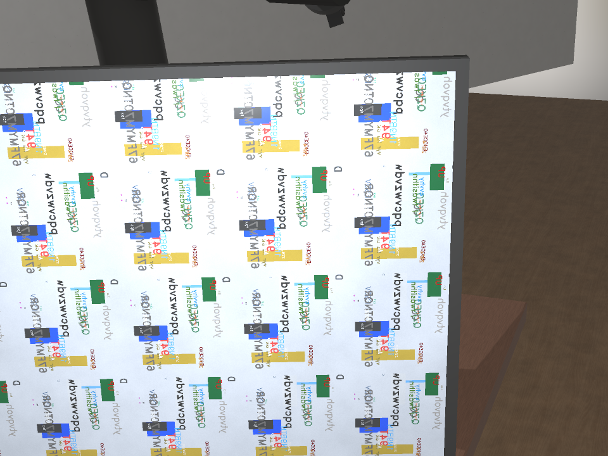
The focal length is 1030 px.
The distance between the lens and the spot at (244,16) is 474 centimetres.
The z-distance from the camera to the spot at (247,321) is 74 centimetres.
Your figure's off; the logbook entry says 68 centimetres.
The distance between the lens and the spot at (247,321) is 68 centimetres.
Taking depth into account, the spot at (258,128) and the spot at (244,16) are 379 centimetres apart.
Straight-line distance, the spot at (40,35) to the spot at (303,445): 332 centimetres.
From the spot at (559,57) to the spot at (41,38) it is 307 centimetres.
